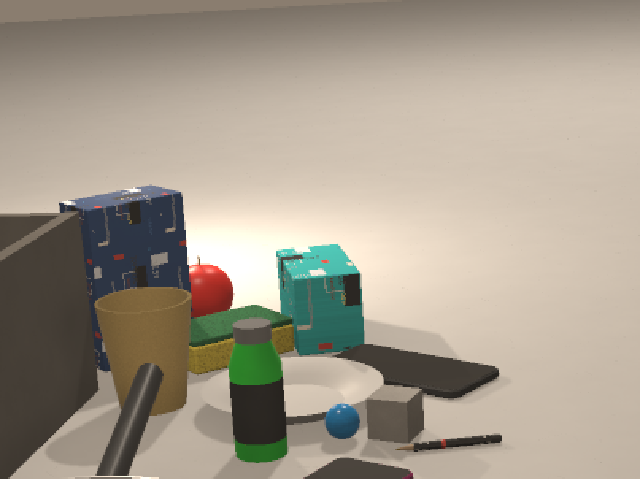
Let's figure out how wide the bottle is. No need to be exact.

0.04 m

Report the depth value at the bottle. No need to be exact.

1.15 m

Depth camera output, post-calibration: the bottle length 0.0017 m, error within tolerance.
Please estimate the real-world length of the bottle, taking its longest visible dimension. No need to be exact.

It looks closer to 0.12 m, so I'd double-check that 0.0017 m.

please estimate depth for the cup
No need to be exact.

1.27 m

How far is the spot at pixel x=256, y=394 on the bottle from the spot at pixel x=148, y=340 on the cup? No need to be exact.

0.15 m

